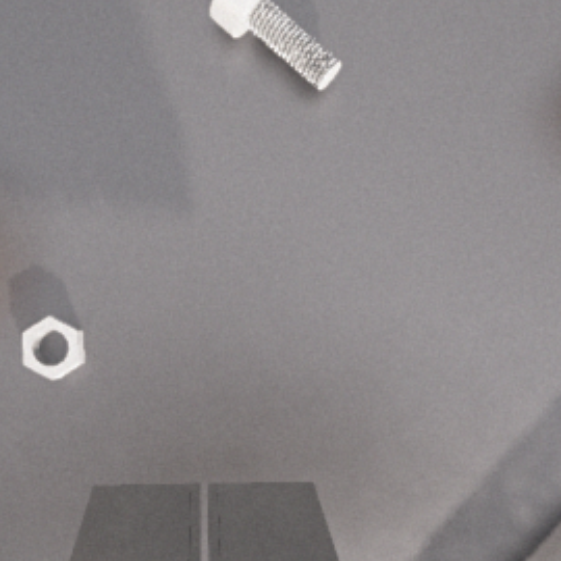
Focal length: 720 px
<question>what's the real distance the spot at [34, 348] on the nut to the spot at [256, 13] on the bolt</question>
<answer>About 70 mm apart.</answer>
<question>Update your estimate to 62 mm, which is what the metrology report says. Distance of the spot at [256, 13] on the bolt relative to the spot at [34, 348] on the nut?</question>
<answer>Using the given value, 62 mm.</answer>
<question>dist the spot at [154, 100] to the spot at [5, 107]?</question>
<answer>24 mm</answer>
